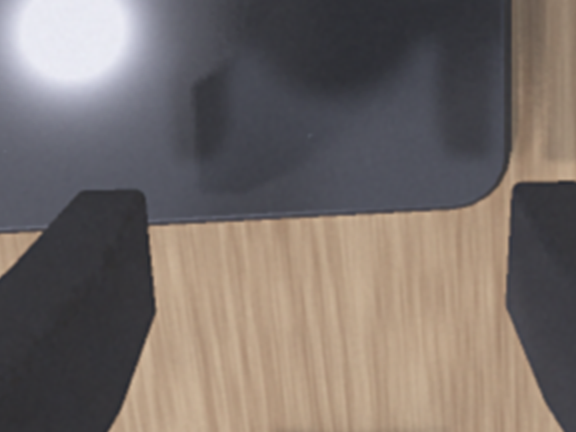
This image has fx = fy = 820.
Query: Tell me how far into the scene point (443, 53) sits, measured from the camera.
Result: approx. 127 millimetres
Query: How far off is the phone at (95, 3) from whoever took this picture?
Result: approx. 127 millimetres
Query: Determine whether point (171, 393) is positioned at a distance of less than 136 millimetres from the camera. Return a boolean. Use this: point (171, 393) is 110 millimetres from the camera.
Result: true
